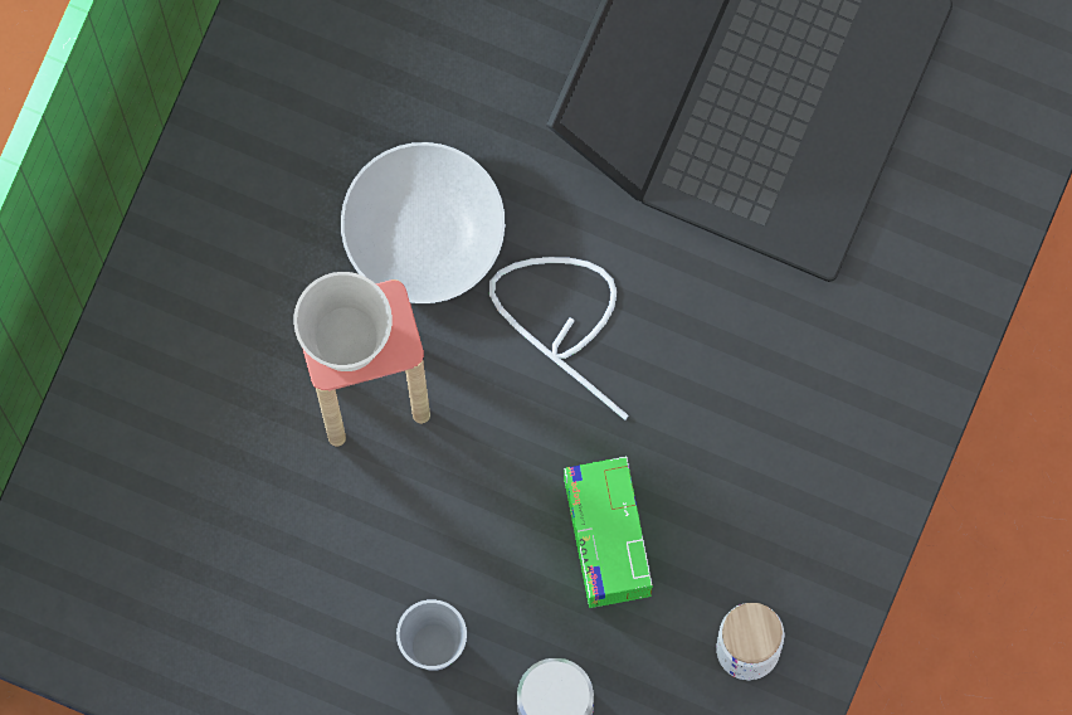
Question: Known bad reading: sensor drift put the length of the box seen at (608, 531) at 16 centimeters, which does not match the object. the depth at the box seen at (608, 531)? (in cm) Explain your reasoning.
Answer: Actual size ≈ 13.9 cm
Edges: (594, 462), (621, 600)
Apparent size = √((621 - 594)² + (600 - 462)²) = 141 px
Focal length ≈ 5620 px
Distance = focal length × actual size / apparent size = 5620 × 13.9 / 141 = 554.0 cm
